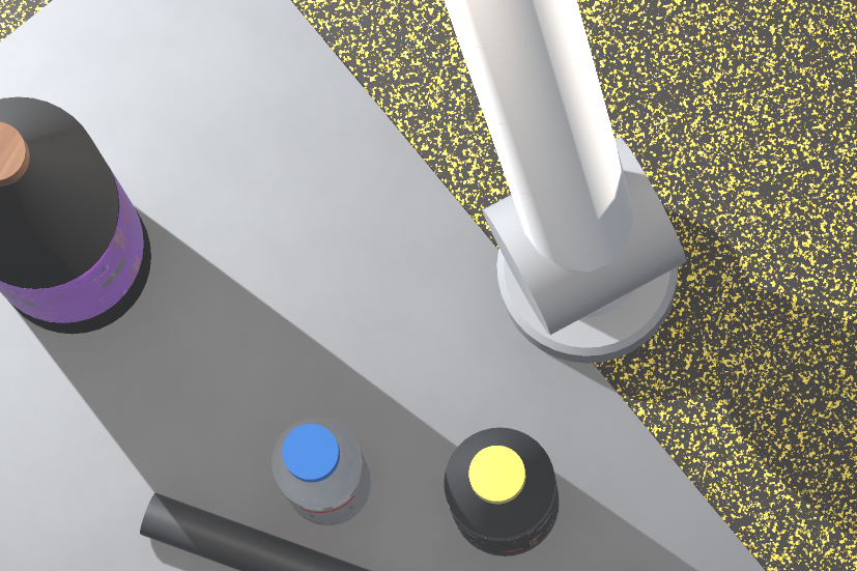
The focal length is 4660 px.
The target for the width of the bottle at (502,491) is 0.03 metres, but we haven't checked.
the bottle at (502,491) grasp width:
0.06 metres
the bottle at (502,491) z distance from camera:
2.48 metres
